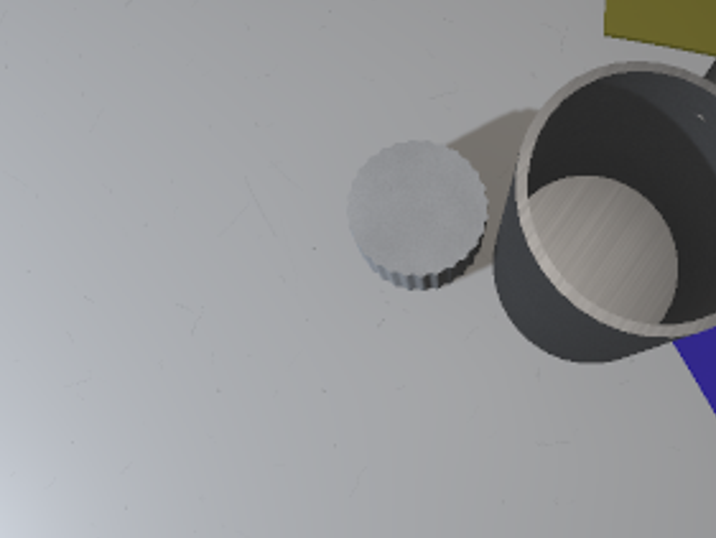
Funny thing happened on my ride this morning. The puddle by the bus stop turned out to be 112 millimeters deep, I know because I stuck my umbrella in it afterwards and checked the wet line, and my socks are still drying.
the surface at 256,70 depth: 302 millimeters
